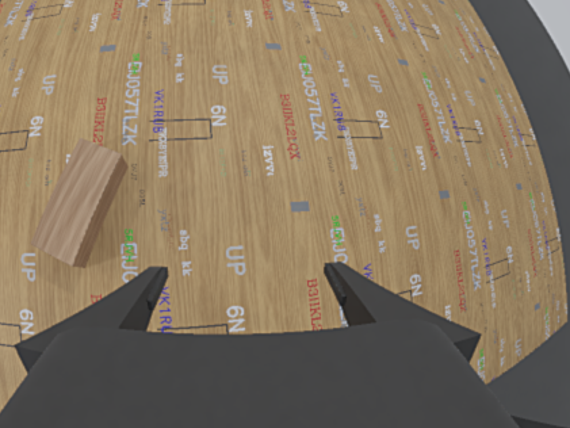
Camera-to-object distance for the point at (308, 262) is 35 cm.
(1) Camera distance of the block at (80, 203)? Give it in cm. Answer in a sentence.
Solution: The camera is 26 cm from the block at (80, 203).
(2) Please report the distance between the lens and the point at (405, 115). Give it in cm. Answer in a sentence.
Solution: That's 44 cm.
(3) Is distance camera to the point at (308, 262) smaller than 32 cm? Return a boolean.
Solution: false
